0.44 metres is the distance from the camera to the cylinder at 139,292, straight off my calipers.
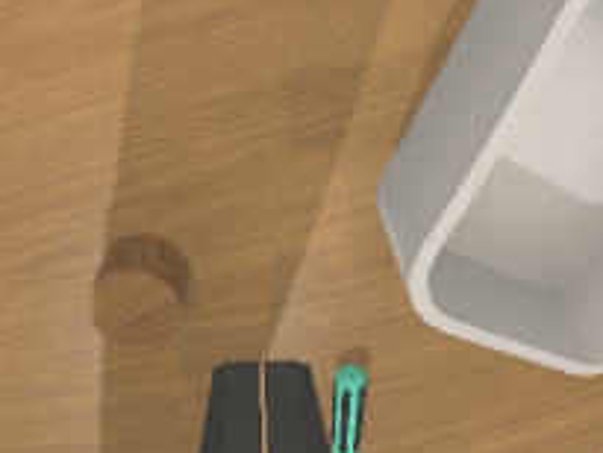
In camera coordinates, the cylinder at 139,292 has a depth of 0.44 metres.
